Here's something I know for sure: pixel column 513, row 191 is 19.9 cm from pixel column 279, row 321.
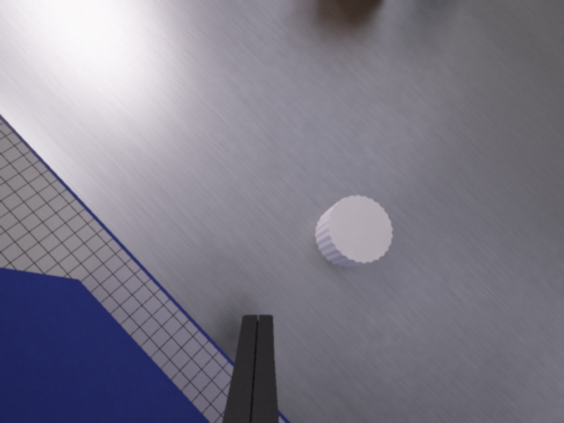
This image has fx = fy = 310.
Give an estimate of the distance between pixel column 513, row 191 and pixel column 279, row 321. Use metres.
0.199
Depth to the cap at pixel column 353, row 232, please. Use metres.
0.171
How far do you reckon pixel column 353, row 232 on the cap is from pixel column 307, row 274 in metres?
0.038
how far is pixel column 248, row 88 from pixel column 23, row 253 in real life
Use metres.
1.079
